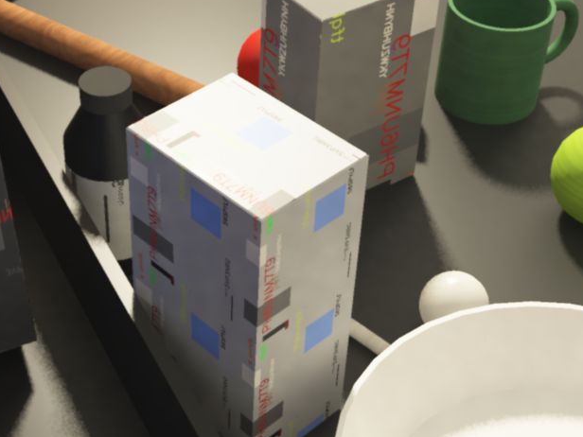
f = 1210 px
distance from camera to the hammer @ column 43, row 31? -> 91.5cm
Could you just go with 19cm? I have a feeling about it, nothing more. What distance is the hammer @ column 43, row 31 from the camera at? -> 91.5cm
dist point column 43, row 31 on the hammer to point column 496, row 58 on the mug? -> 33.9cm
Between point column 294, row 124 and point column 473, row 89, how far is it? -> 32.5cm
